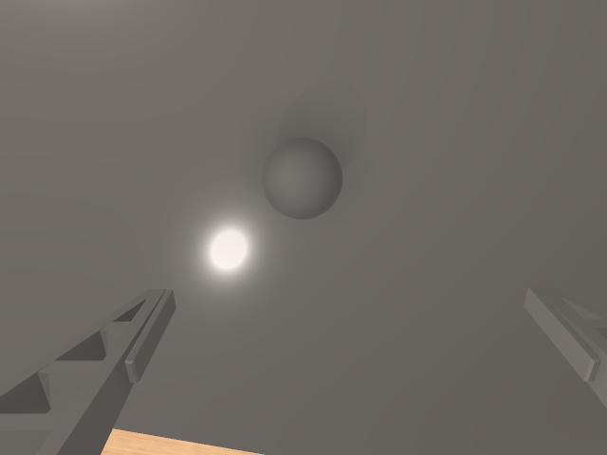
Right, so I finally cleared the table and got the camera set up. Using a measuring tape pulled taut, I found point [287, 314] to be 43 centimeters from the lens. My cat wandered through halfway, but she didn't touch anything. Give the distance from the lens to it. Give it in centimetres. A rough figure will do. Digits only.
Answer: 43
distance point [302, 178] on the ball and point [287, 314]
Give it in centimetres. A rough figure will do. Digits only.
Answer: 18
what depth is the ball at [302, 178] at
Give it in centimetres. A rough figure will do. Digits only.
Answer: 30
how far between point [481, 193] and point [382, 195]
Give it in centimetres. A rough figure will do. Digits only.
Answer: 9
